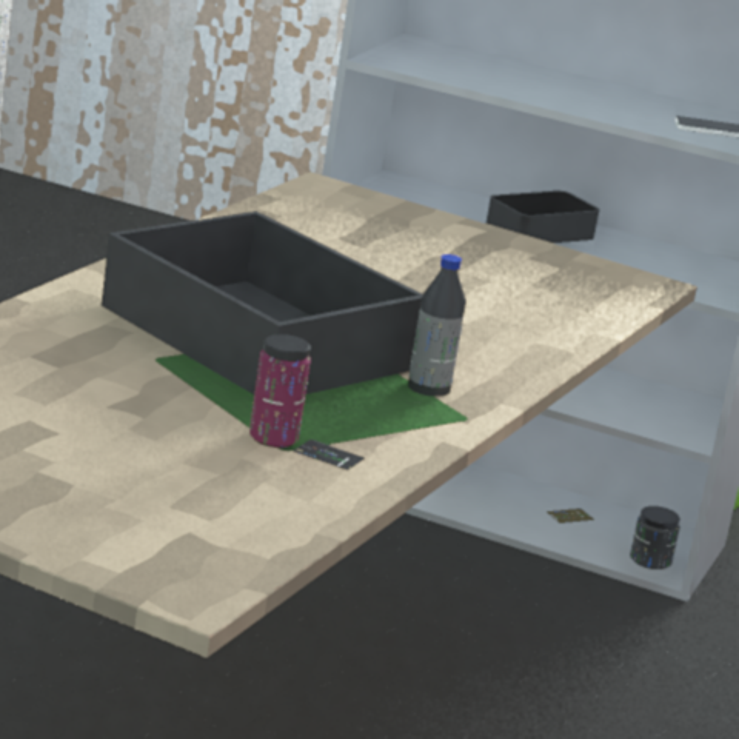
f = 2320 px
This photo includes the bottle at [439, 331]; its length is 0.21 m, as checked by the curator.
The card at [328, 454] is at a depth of 3.13 m.
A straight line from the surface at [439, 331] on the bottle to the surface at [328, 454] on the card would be 0.31 m long.
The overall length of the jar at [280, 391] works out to 0.15 m.
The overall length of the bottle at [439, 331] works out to 0.21 m.
